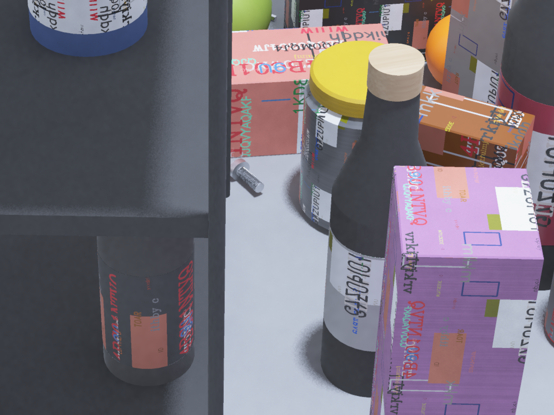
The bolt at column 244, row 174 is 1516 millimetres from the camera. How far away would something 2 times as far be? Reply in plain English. Going by the figure you gave, it's 3032 millimetres.
